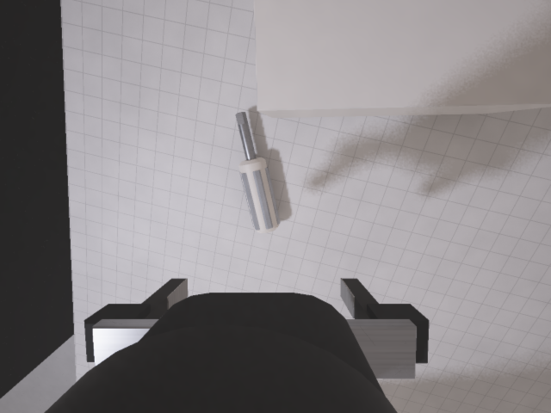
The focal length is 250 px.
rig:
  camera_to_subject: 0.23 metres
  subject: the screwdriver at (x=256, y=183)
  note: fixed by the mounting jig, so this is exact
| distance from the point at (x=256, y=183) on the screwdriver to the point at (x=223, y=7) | 0.157 metres. |
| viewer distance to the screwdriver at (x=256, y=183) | 0.23 metres. |
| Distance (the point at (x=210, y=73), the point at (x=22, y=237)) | 0.531 metres. |
